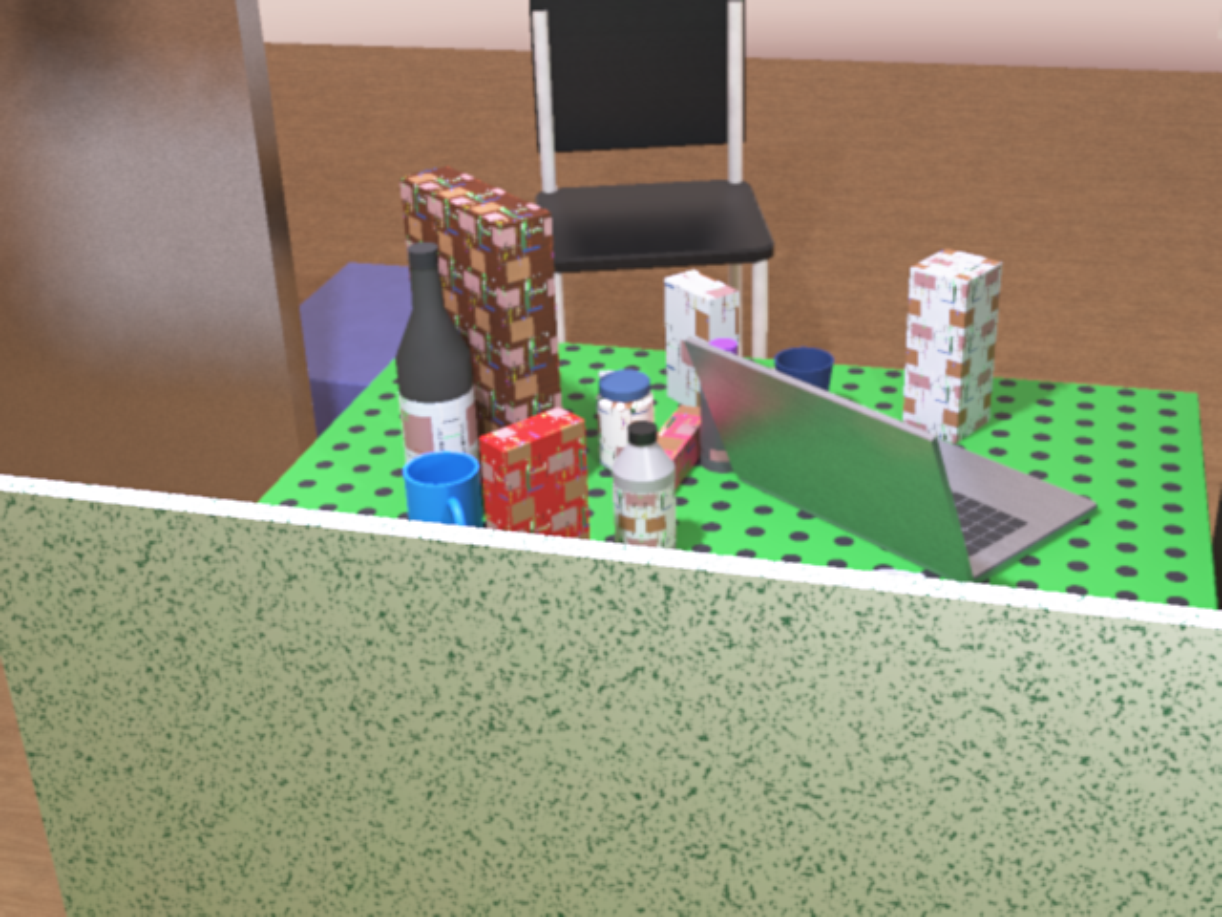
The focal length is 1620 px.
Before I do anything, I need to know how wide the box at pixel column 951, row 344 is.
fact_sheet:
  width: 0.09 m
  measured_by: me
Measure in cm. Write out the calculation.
True size = 9.0 cm (as stated)
So the width is 9.0 cm.
